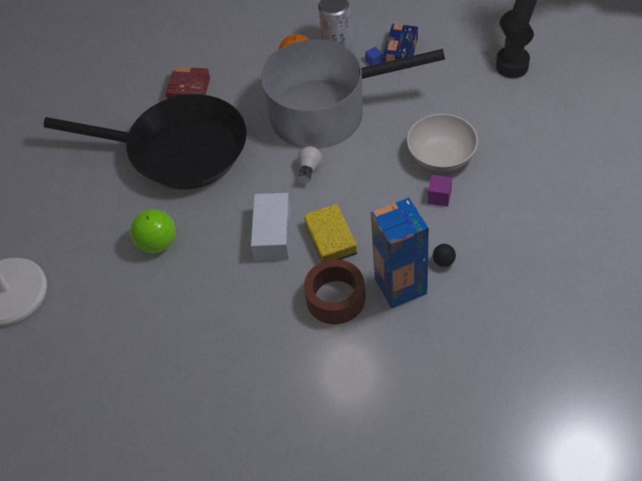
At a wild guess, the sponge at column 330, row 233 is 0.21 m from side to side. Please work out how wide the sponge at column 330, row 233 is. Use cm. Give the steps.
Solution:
Distance ≈ 174.7 cm
Opposite edges: (313, 241), (347, 226)
Apparent size = √((347 − 313)² + (241 − 226)²) = 37 px
Focal length ≈ 940 px
True size = distance × apparent size / focal length = 174.7 × 37 / 940 = 6.9 cm
